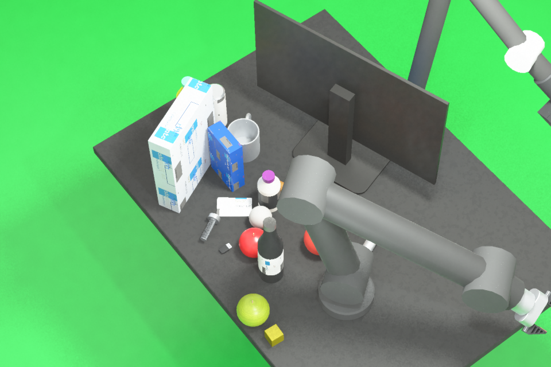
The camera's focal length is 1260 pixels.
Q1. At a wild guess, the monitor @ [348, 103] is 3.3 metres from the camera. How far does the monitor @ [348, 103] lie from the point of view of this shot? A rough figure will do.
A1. About 3 metres from the camera.

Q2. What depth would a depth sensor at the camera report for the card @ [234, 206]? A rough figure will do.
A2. That's 3.1 metres.

